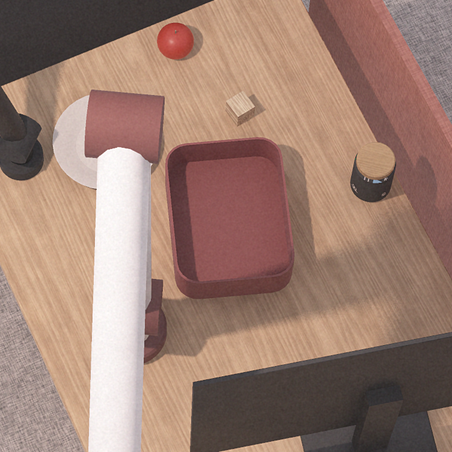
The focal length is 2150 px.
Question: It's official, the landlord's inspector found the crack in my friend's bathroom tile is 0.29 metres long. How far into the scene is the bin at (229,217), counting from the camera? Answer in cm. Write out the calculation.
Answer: True size ≈ 21.0 cm
Opposite edges: (169, 224), (288, 211)
Apparent size = √((288 − 169)² + (224 − 211)²) = 120 px
Depth = focal length × true size ÷ apparent size = 2150 × 21.0 ÷ 120 = 376.2 cm
